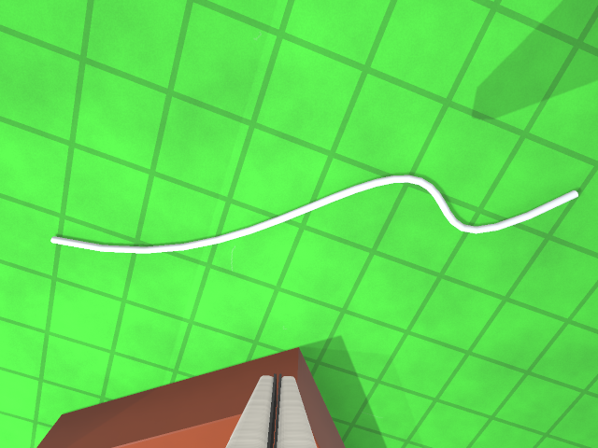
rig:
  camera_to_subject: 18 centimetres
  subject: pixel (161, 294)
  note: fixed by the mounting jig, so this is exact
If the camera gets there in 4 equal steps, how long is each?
That would be 4.5 centimetres.
